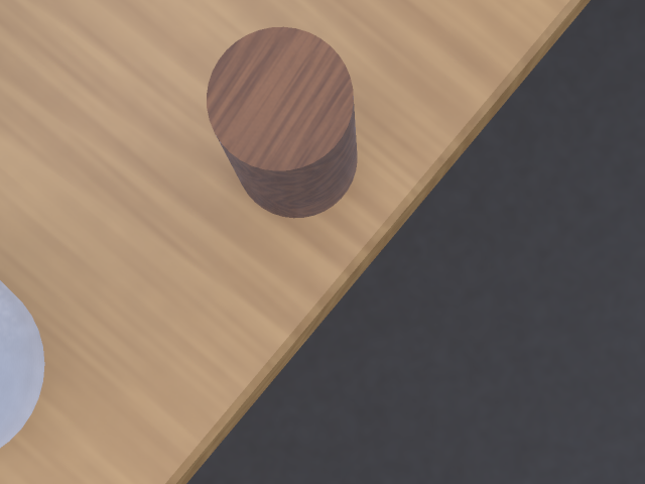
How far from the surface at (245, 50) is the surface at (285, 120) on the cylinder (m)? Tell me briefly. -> About 0.018 m.
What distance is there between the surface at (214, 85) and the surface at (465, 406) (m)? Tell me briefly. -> 0.876 m or so.
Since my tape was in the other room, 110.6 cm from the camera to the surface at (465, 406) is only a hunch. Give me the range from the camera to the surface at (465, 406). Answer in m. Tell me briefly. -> Depth: 1.167 m.
